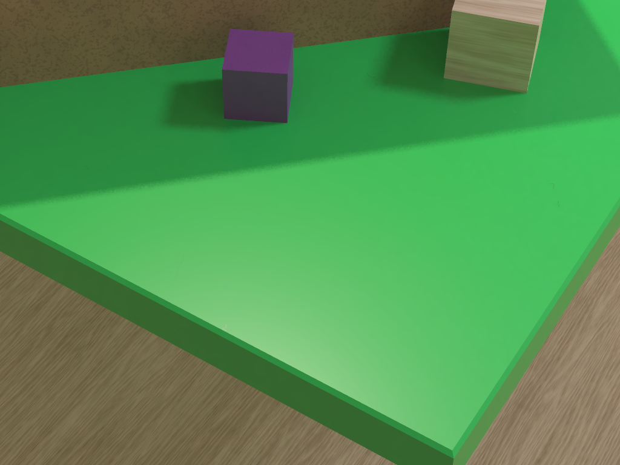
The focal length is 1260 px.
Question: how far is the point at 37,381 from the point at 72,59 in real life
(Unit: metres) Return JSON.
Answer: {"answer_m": 0.766}

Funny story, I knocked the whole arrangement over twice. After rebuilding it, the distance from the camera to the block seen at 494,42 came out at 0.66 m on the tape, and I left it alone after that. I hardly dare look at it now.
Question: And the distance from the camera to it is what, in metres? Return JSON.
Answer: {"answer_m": 0.66}

